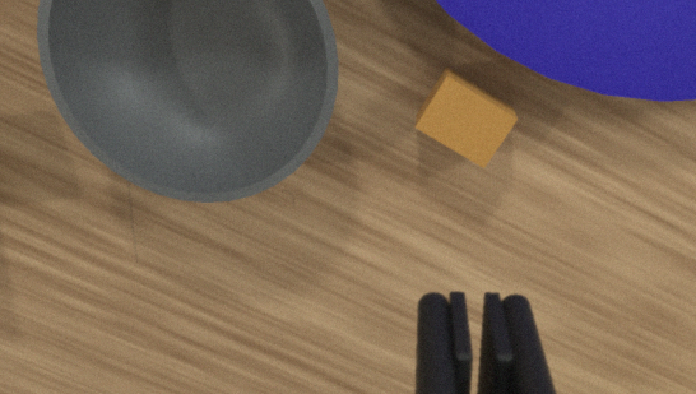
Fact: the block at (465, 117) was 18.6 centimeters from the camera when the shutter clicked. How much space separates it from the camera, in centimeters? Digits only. 18.6
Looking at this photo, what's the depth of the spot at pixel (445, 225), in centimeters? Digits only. 21.2
